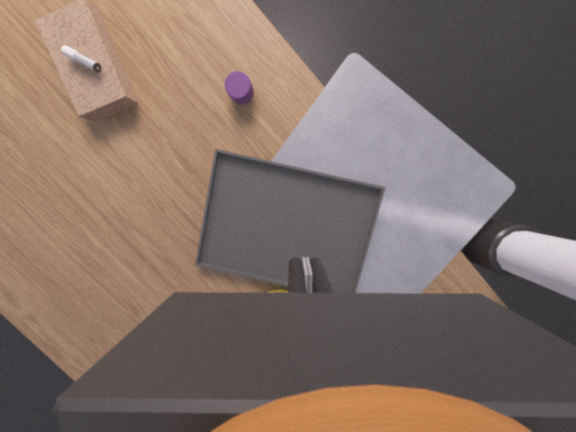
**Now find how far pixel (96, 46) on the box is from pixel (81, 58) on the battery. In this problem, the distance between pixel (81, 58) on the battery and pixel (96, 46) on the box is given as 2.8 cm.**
2.8 cm.

